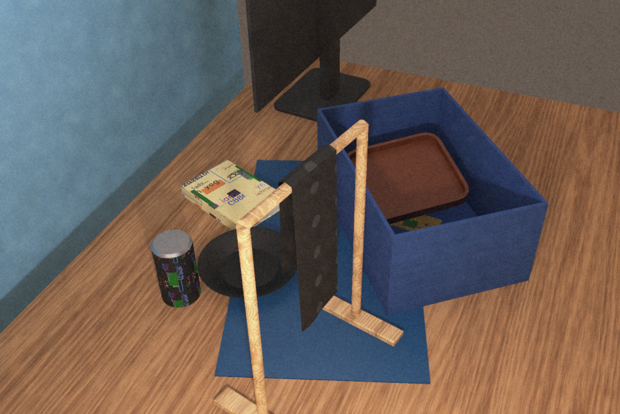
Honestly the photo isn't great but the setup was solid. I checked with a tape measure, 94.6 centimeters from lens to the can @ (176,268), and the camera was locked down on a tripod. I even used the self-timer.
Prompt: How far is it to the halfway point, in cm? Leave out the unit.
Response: 47.3

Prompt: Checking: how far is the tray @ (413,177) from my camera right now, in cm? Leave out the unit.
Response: 110.5

